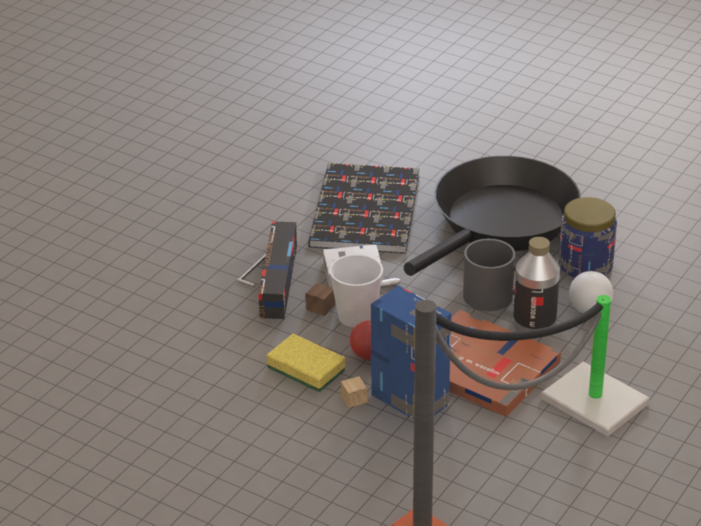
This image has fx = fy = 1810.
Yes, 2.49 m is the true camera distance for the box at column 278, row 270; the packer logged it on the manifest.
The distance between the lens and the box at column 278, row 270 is 2.49 m.
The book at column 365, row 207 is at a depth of 2.67 m.
